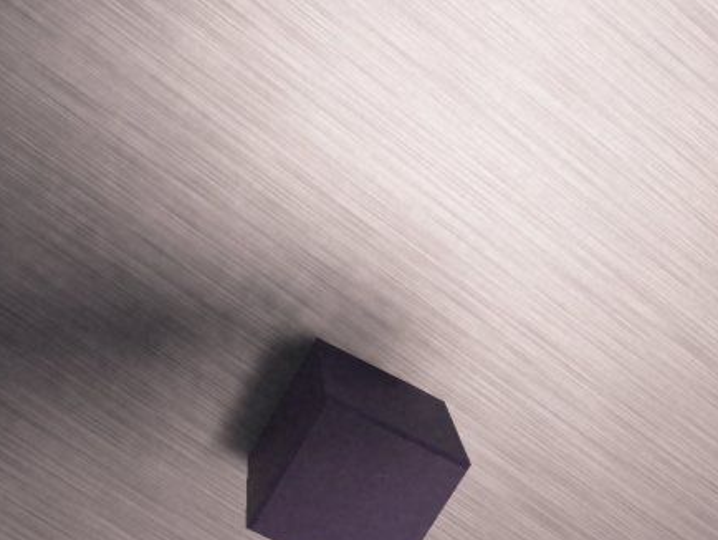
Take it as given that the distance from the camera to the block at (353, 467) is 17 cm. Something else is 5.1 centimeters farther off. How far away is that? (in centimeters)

22.1 centimeters

